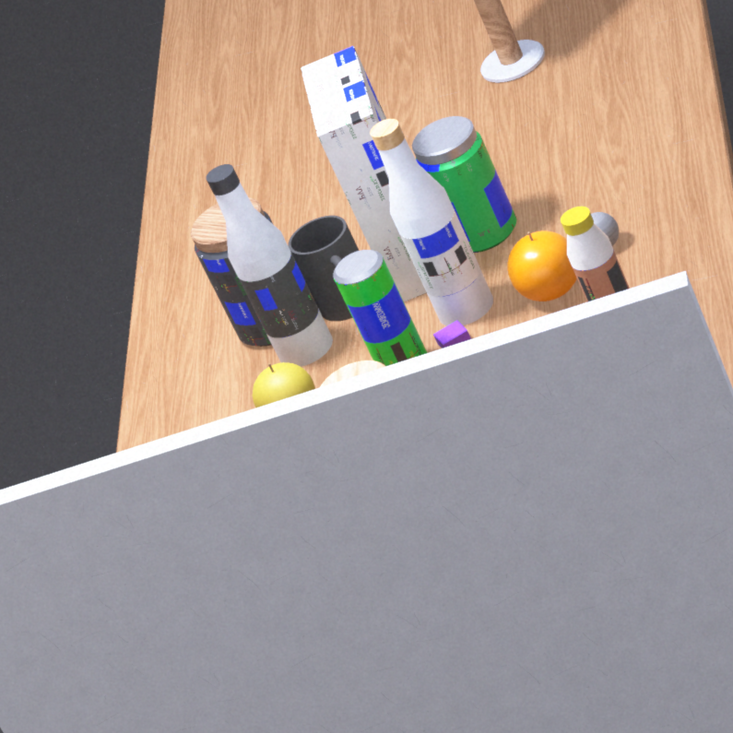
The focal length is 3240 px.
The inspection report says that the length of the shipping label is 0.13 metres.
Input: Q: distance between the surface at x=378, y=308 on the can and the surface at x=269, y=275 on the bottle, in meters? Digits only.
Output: 0.14
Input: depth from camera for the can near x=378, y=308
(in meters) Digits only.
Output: 3.21
